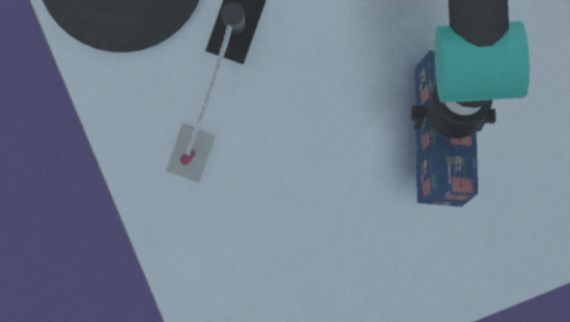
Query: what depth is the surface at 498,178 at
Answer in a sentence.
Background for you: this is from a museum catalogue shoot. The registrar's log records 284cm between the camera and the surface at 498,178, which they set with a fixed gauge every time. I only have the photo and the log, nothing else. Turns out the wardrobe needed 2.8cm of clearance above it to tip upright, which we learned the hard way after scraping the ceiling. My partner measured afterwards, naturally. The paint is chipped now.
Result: I'll go with the given 284cm.
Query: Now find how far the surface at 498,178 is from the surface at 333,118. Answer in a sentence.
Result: It comes to 32cm.
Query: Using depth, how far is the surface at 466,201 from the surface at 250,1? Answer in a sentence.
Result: I get 55cm.
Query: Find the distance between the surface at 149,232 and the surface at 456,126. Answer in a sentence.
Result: I get 66cm.
